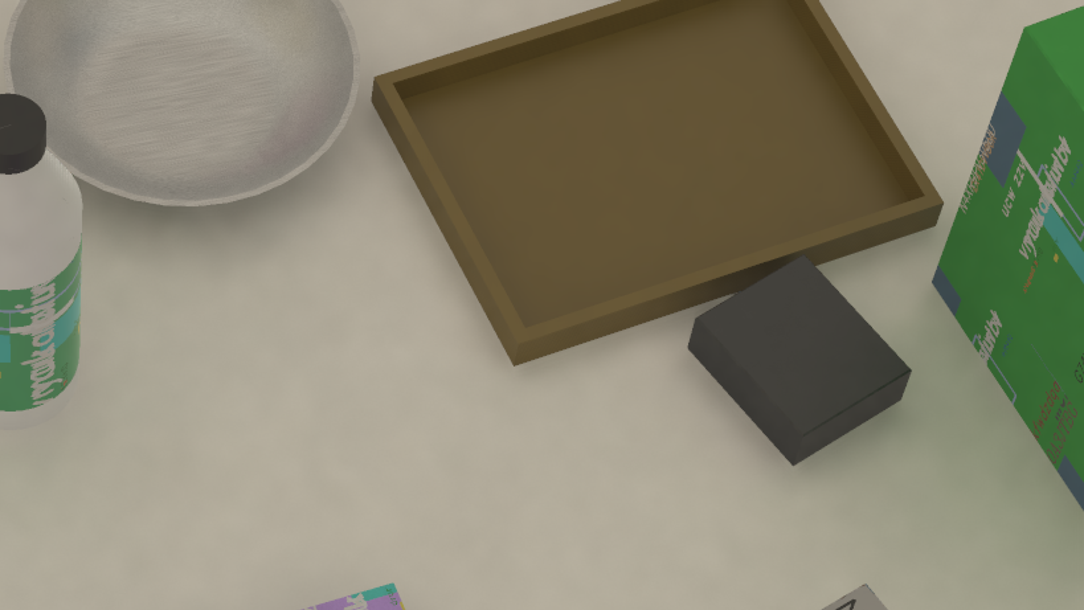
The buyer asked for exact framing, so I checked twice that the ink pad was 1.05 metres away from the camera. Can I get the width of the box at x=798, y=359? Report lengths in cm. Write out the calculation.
Depth ≈ 163.8 cm
Edge pixels: (739, 292), (859, 425)
Size in the image = √((859 - 739)² + (425 - 292)²) = 179 px
Focal length ≈ 3780 px
Actual size = depth × size in the image / focal length = 163.8 × 179 / 3780 = 7.8 cm
